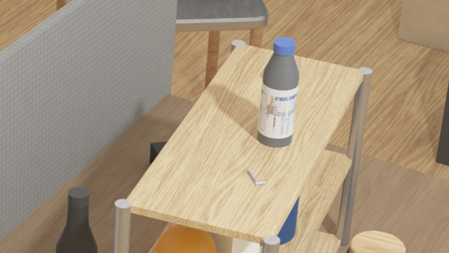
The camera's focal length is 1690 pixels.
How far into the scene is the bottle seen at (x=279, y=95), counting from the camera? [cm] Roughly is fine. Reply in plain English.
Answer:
Along the camera's viewing axis, the bottle seen at (x=279, y=95) is 231 cm out.
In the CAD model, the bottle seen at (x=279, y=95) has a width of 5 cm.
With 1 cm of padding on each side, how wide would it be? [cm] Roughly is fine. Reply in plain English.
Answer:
Going by the figure you gave, it's 7 cm.
